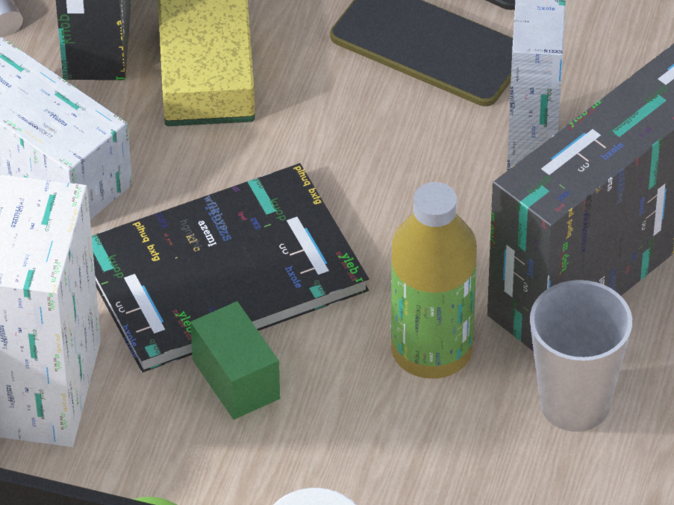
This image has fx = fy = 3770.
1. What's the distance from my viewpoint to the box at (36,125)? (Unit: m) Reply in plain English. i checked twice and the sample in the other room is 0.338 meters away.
Measured from the camera, the box at (36,125) is 2.79 metres away.
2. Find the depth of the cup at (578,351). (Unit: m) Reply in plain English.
The camera is separated from the cup at (578,351) by 2.71 metres.
